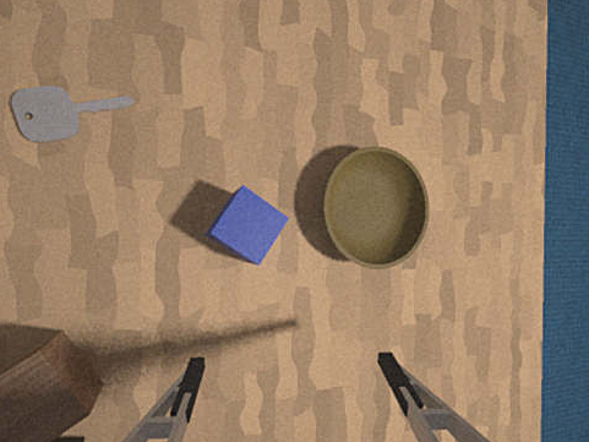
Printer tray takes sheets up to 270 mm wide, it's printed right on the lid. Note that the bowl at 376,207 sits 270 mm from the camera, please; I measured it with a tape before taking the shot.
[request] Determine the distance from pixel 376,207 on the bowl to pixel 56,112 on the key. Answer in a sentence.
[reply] Pixel 376,207 on the bowl and pixel 56,112 on the key are 223 mm apart.
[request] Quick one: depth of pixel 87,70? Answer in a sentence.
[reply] The range from the camera to pixel 87,70 is 207 mm.
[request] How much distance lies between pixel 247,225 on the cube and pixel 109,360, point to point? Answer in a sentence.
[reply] The Euclidean distance from pixel 247,225 on the cube to pixel 109,360 measures 122 mm.
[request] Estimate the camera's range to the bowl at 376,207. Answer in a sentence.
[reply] The distance between the lens and the bowl at 376,207 is 270 mm.
